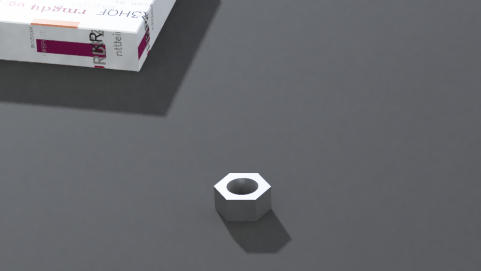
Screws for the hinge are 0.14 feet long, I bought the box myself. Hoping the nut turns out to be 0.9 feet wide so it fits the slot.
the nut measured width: 0.1 feet
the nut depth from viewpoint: 4.1 feet
